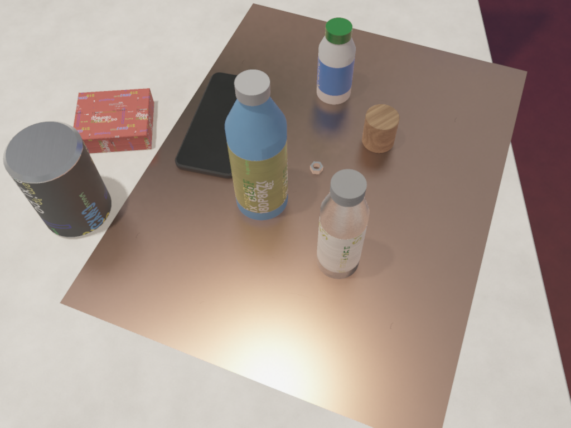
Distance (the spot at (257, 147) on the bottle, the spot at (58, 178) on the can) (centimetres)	18.6
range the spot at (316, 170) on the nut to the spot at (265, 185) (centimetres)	10
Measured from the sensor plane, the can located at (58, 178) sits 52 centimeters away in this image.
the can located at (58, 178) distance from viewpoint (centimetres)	52
